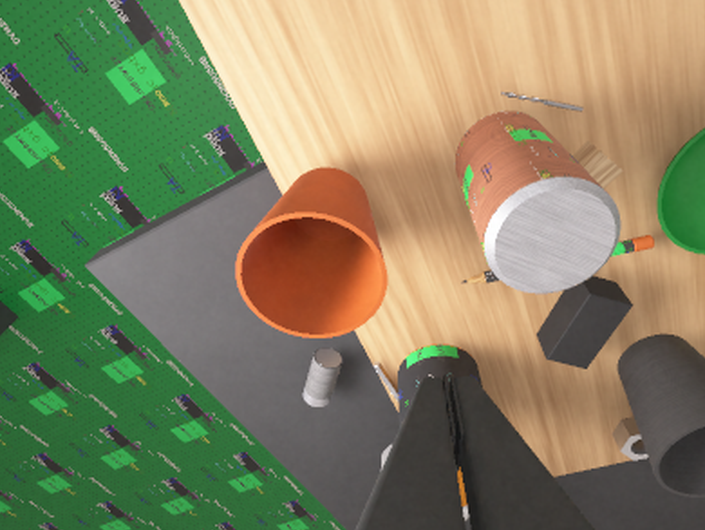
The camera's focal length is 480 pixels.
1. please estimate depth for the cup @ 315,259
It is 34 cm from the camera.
34 cm
